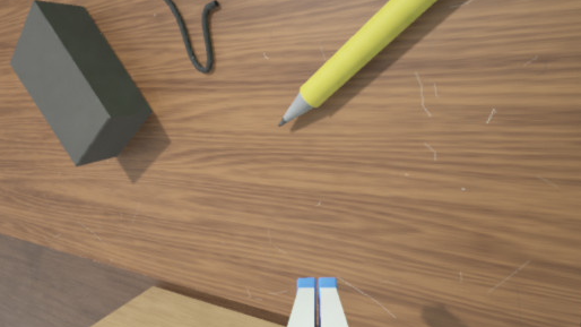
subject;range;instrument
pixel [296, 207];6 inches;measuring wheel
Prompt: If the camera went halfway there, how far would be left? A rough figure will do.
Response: That would be 3 inches.

